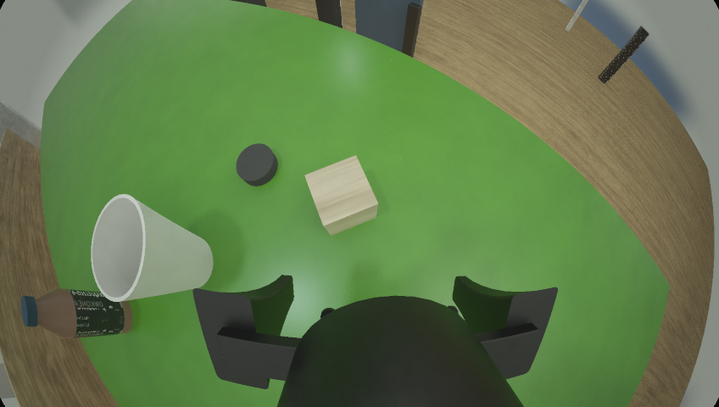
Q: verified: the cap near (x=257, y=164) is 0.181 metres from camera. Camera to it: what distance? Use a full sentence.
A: In camera coordinates, the cap near (x=257, y=164) has a depth of 0.181 metres.
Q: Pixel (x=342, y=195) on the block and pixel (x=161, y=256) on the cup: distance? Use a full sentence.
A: A straight line from pixel (x=342, y=195) on the block to pixel (x=161, y=256) on the cup would be 0.111 metres long.
